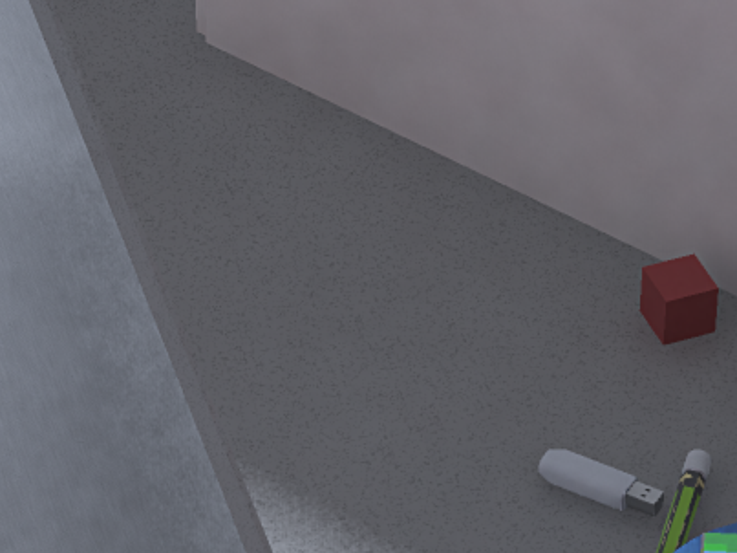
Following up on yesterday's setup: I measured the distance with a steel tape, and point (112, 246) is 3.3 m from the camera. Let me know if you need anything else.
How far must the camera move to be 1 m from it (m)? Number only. 2.3
